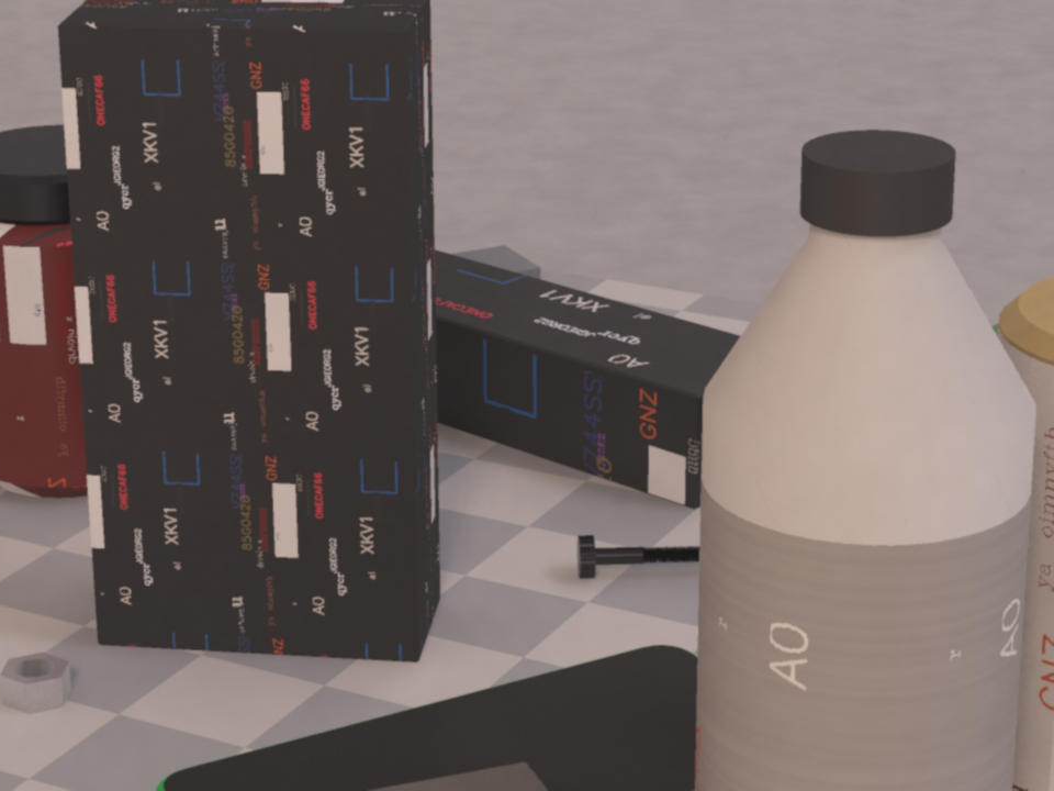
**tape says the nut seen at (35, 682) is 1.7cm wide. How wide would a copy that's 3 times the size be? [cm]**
5.1

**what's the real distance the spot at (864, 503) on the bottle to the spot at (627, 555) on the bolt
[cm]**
23.2

